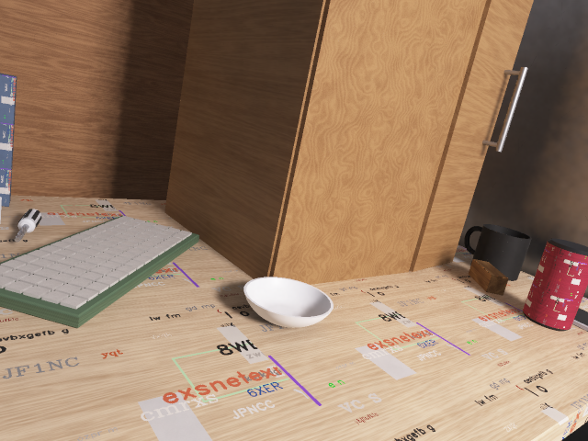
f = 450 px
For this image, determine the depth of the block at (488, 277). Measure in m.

0.759

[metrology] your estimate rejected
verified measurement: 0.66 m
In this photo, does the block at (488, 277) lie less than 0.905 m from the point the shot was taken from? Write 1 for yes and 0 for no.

1

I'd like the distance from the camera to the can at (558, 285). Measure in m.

0.555

